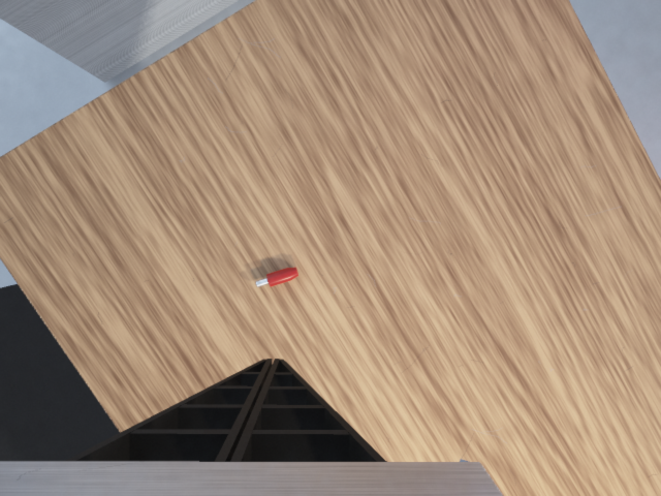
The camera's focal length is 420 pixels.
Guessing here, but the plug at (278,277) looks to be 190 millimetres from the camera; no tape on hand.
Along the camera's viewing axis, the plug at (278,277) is 340 millimetres out.
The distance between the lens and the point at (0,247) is 341 millimetres.
